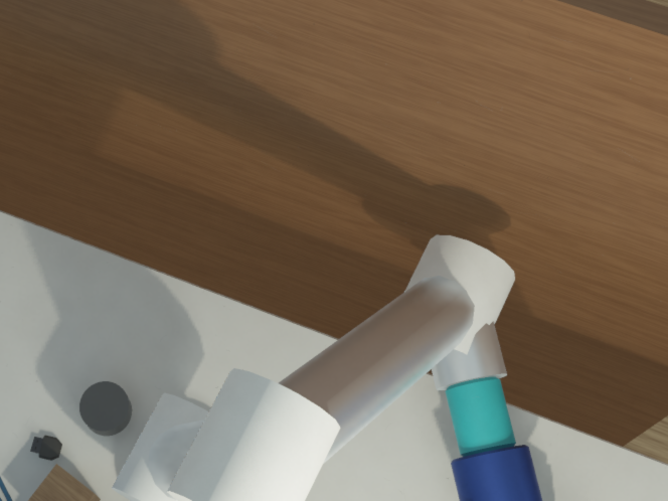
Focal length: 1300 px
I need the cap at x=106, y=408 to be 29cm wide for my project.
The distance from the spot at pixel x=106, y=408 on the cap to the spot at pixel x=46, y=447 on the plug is 7cm.
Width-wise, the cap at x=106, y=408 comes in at 5cm.
